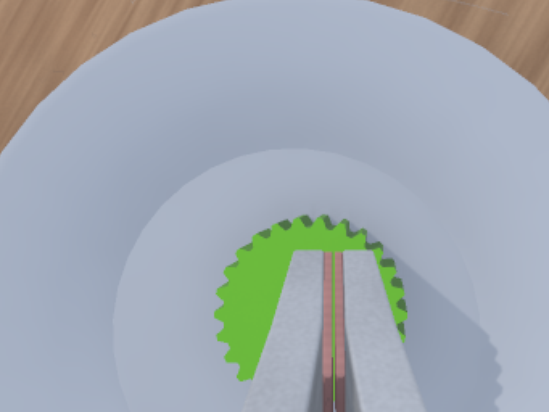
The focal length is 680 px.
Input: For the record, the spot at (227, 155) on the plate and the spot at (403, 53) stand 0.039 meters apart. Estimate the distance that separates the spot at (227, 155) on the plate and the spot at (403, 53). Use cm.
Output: 3.9
